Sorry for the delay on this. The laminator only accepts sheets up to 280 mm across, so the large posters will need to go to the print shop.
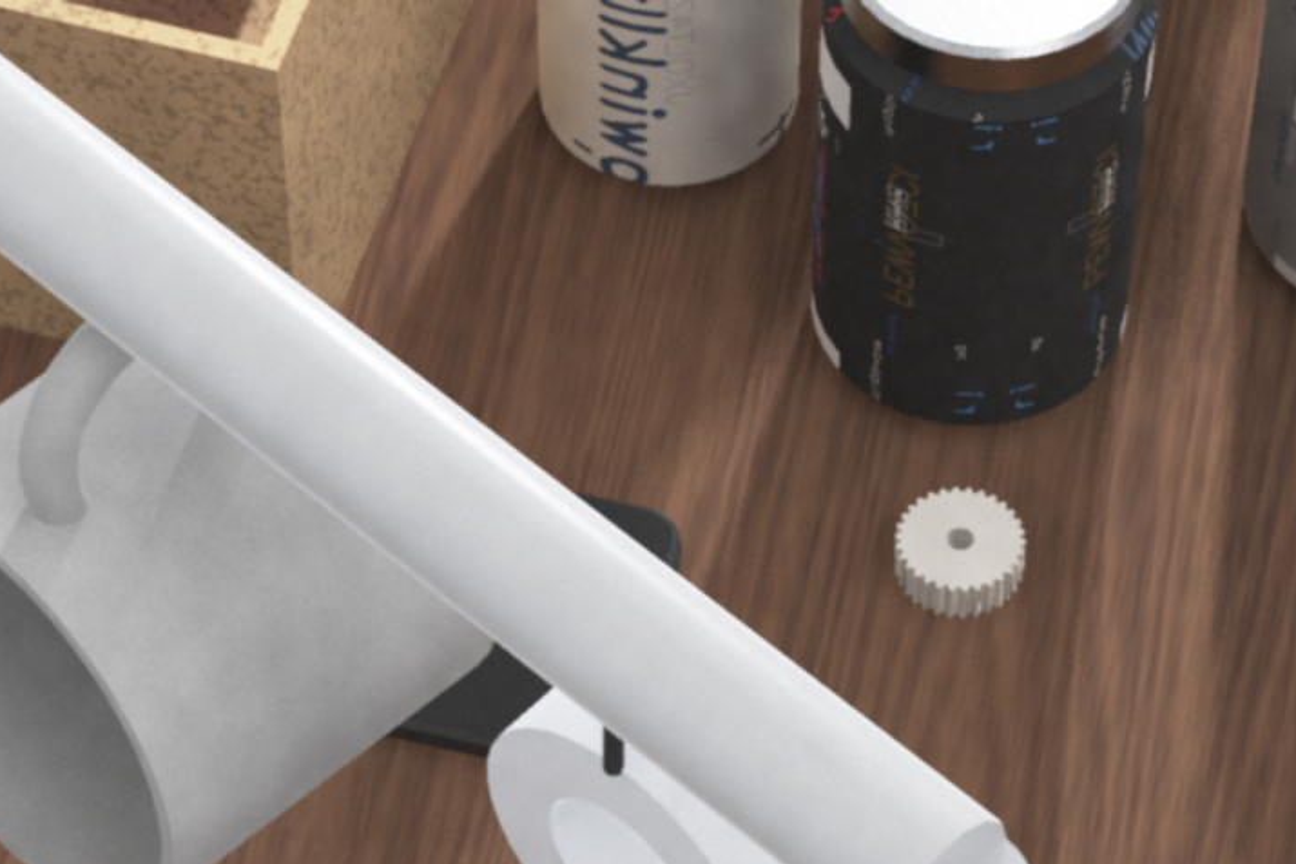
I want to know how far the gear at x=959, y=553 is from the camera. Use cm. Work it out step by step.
Real span: about 3.1 cm
Endpoints: (894, 552), (1023, 552)
Apparent span = 1023 - 894 = 129 px
Focal length: about 6010 px
Distance from the camera = focal length * real span / apparent span = 6010 * 3.1 / 129 = 144.4 cm
